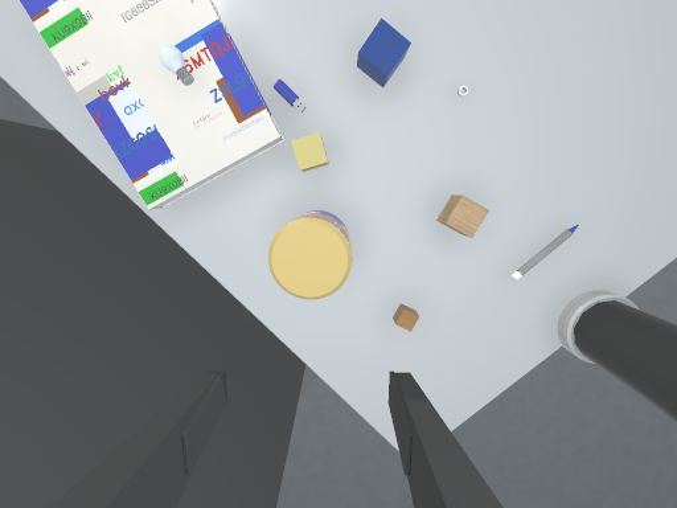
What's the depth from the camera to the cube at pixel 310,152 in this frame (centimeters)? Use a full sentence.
The camera sees the cube at pixel 310,152 at a depth of 33.2 cm.

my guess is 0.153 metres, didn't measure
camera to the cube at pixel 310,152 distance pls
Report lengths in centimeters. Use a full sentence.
The camera sees the cube at pixel 310,152 at a depth of 33.2 cm.

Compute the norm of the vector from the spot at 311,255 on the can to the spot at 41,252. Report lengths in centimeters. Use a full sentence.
The segment joining the spot at 311,255 on the can and the spot at 41,252 has a length of 65.8 cm.

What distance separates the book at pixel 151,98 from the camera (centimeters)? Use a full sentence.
The distance from the camera to the book at pixel 151,98 is 32.5 cm.

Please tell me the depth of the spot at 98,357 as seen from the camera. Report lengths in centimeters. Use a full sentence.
The spot at 98,357 has a depth from the camera of 55.5 cm.

